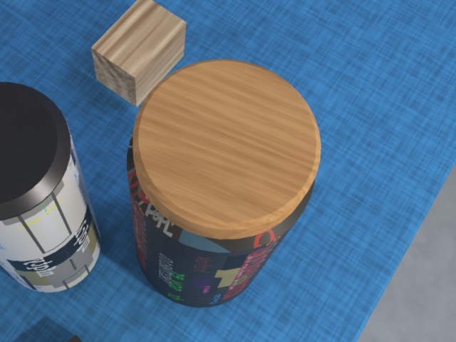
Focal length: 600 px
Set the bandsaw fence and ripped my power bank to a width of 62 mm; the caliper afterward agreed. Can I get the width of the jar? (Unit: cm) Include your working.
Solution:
Distance: about 21.3 cm
Opposite edges: (127, 161), (305, 206)
Size in pixels = sqrt((305 - 127)^2 + (206 - 161)^2) = 184 px
Physical size = distance * size in pixels / focal length = 21.3 * 184 / 600 = 6.5 cm
